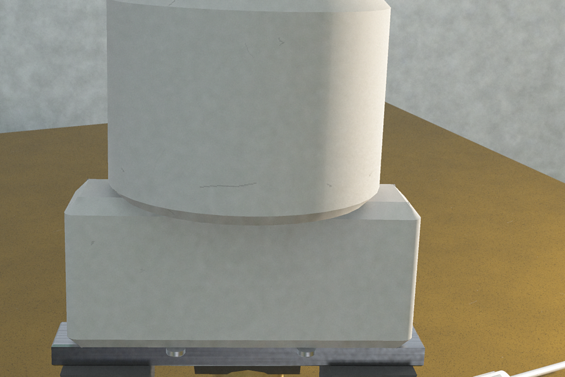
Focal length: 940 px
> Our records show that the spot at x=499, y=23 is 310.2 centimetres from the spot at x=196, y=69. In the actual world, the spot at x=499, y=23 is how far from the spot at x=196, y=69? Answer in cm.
310.2 cm
